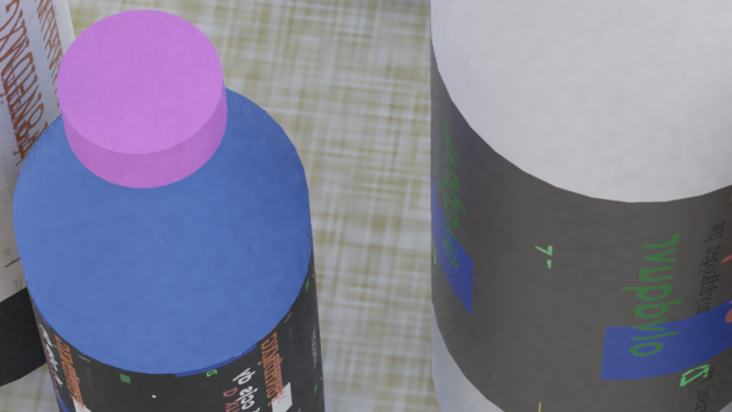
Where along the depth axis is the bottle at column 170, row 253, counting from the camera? 58.8 centimetres
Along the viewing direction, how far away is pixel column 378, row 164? 74.1 centimetres
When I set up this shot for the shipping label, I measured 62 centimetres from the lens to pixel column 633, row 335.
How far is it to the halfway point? 31 centimetres
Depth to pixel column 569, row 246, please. 59 centimetres
